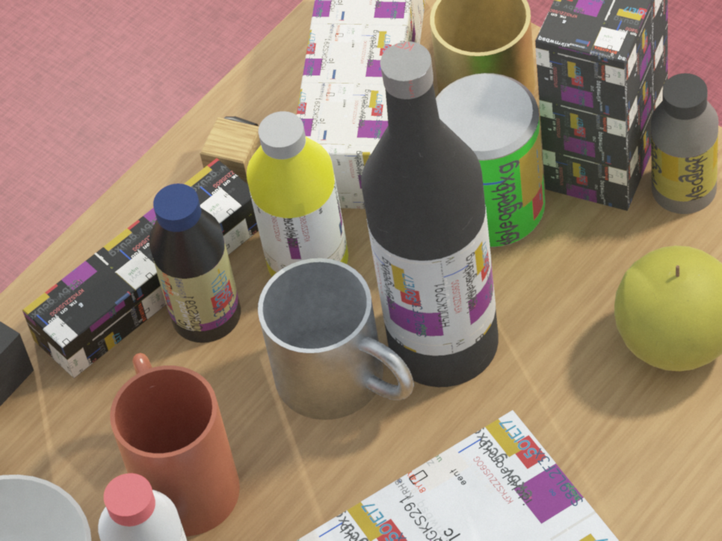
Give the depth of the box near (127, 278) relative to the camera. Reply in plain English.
5.6 feet from the camera.
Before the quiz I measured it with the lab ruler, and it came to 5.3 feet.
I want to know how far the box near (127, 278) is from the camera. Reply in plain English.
It's 5.3 feet.
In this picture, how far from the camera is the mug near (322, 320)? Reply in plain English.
Depth: 5.3 feet.
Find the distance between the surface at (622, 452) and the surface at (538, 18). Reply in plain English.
It comes to 3.6 feet.
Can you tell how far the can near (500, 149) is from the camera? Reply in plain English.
5.1 feet.
